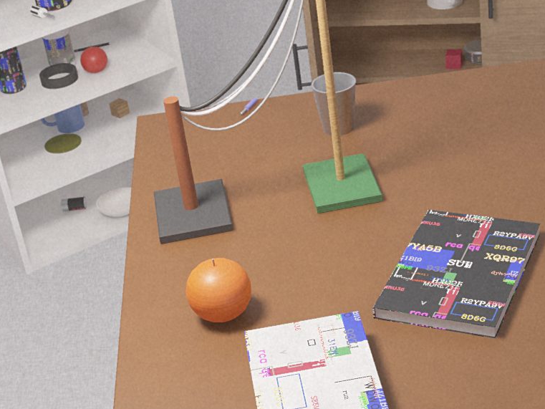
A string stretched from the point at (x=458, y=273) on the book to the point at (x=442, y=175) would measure 0.9 ft.
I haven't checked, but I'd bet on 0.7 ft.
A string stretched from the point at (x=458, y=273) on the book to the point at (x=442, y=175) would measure 0.9 ft.
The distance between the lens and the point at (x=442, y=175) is 5.8 ft.
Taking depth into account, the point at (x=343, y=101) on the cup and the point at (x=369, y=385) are 2 ft apart.
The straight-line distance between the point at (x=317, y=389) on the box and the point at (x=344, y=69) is 6.8 ft.
